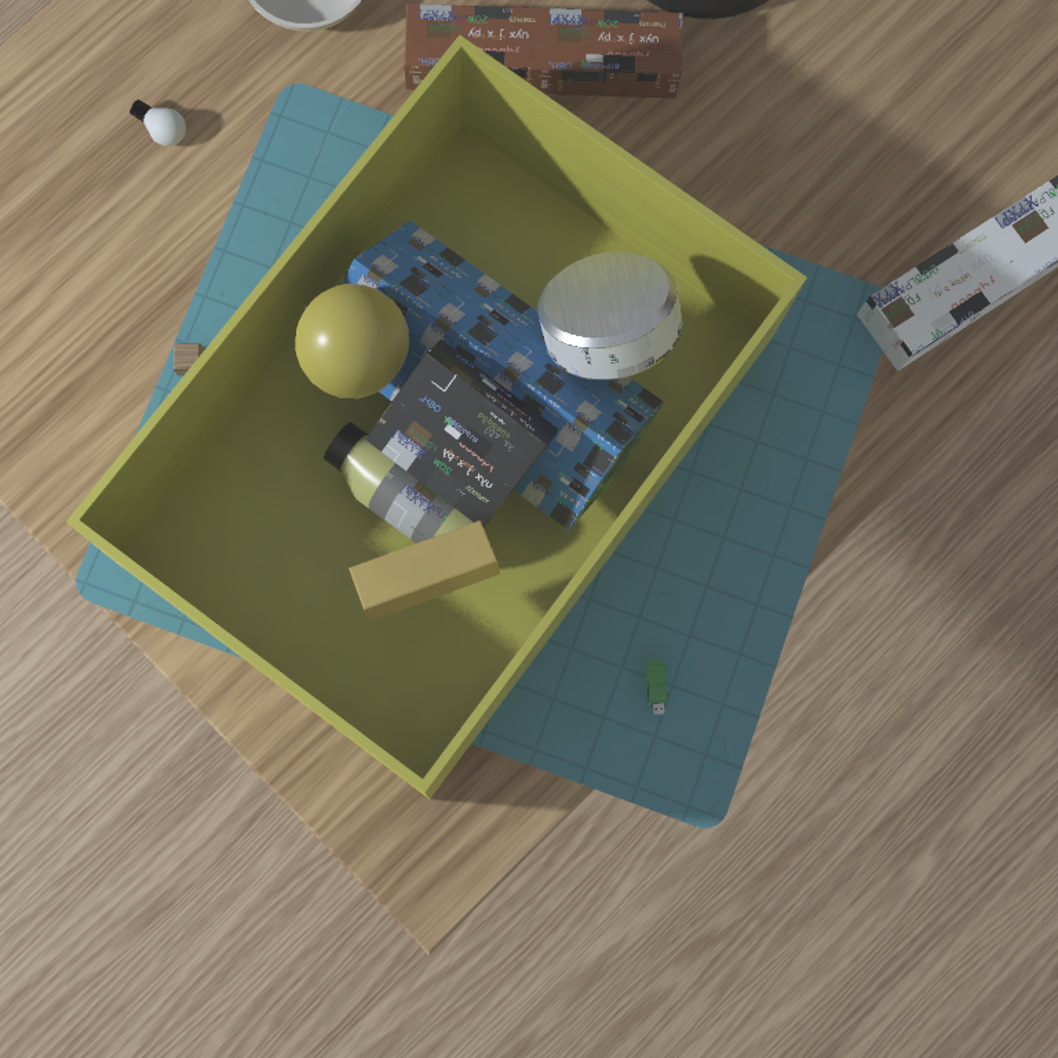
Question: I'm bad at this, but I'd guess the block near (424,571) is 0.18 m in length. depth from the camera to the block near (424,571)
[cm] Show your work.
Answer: True size ~ 8.2 cm
Opposite edges: (359, 594), (490, 546)
Size in pixels = sqrt((490 - 359)**2 + (594 - 546)**2) = 140 px
Focal length ~ 1720 px
Depth = focal length * true size / size in pixels = 1720 * 8.2 / 140 = 100.7 cm
